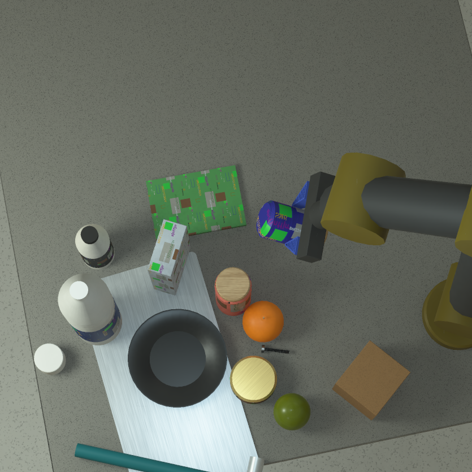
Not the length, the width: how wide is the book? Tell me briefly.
0.12 metres wide.
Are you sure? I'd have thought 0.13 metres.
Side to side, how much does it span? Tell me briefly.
I'd put it at 0.12 metres.
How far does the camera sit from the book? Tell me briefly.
It's 2.51 metres away.
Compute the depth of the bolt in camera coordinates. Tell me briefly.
Roughly 2.45 metres from the viewpoint.
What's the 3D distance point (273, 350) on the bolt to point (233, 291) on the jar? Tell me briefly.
About 0.18 metres, straight-line.
